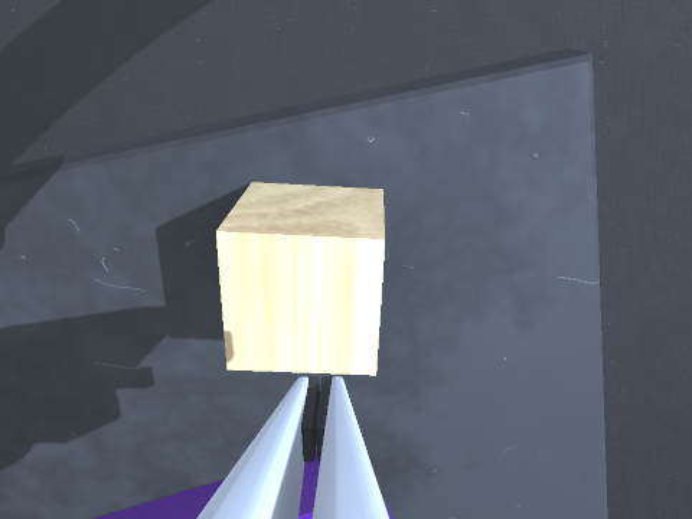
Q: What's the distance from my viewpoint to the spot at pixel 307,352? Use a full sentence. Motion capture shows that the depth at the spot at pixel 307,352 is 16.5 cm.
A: Along the camera's viewing axis, the spot at pixel 307,352 is 16.5 cm out.
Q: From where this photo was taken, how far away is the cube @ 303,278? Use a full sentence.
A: The distance from the camera to the cube @ 303,278 is 15.4 cm.
